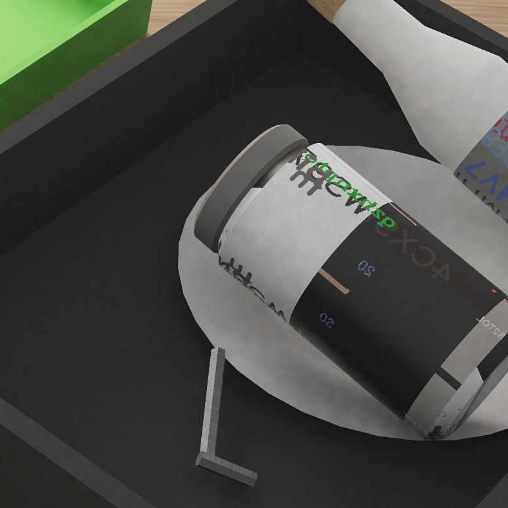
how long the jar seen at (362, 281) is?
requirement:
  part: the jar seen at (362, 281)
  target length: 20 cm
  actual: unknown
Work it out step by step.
Distance ≈ 90.4 cm
Edges: (226, 168), (492, 389)
Size in pixels = √((492 − 226)² + (389 − 168)²) = 346 px
Focal length ≈ 2000 px
Actual size = distance × size in pixels / focal length = 90.4 × 346 / 2000 = 15.6 cm
